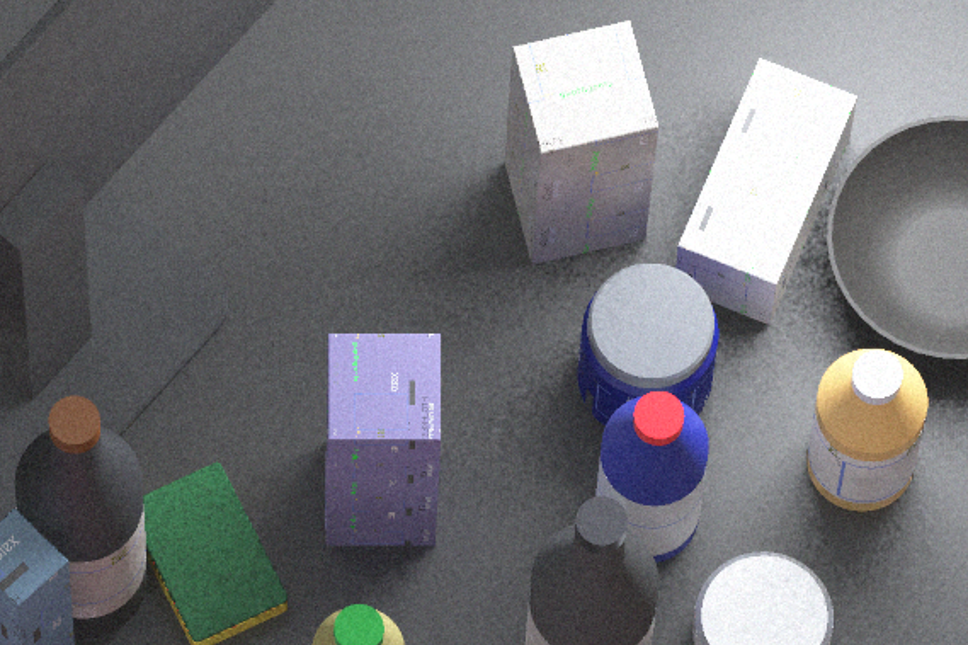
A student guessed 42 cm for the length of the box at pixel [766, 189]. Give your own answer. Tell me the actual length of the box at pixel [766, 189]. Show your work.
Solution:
Depth ≈ 549.7 cm
Edge pixels: (716, 302), (812, 80)
Apparent size = √((812 − 716)² + (302 − 80)²) = 242 px
Focal length ≈ 8910 px
True size = depth × apparent size ÷ focal length = 549.7 × 242 ÷ 8910 = 14.9 cm
